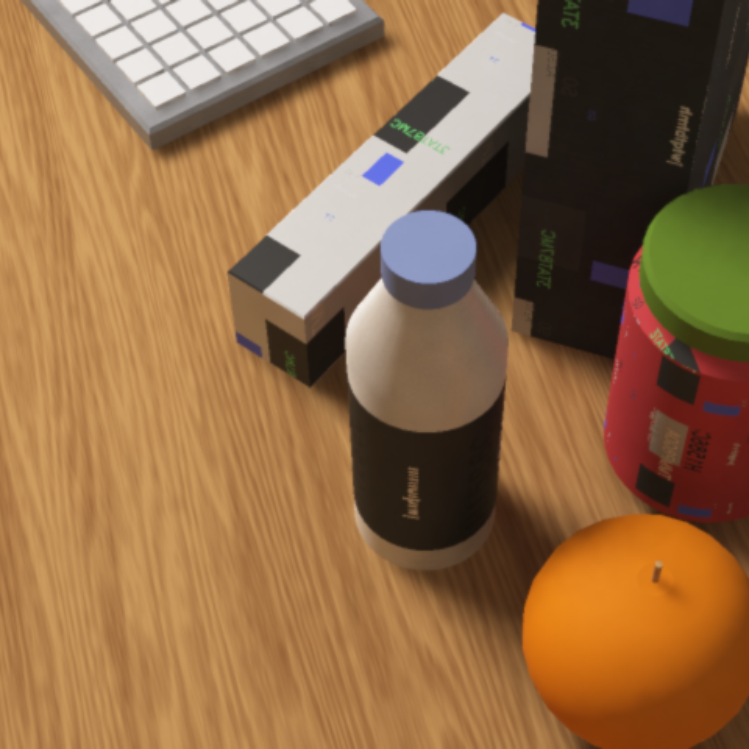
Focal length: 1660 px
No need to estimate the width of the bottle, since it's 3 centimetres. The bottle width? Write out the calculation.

Actual span = 3.0 cm (as stated)
There's nothing to calculate: the width is 3.0 cm.
